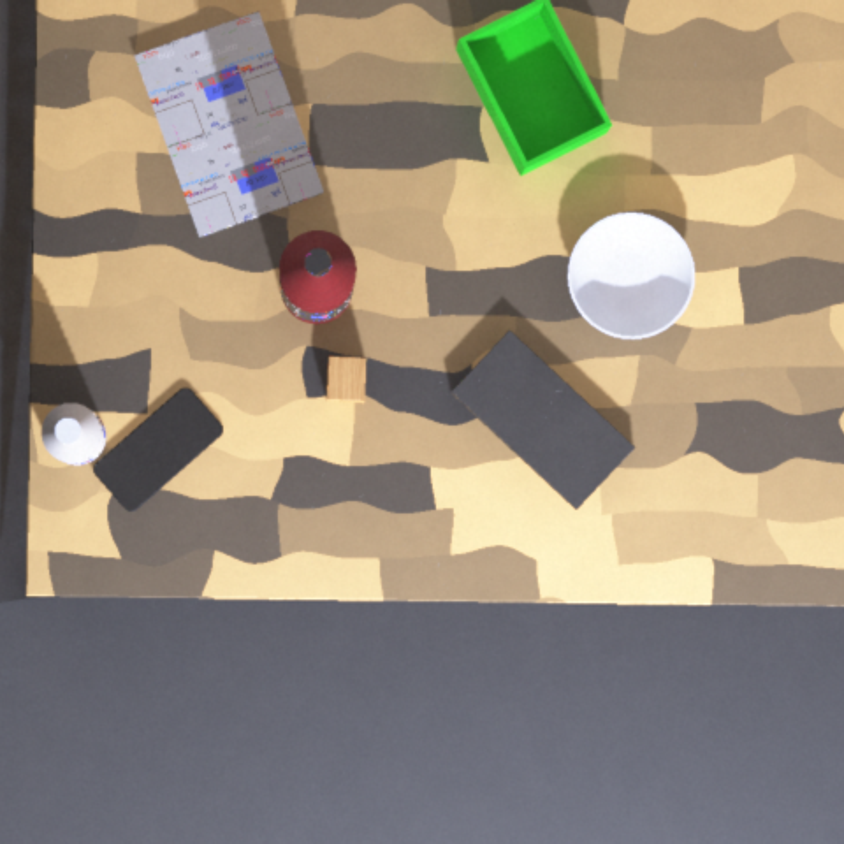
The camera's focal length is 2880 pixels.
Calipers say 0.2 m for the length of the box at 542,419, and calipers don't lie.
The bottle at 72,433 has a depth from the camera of 3.3 m.
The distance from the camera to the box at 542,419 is 3.4 m.
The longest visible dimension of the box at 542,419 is 0.2 m.
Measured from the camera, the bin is 3.4 m away.
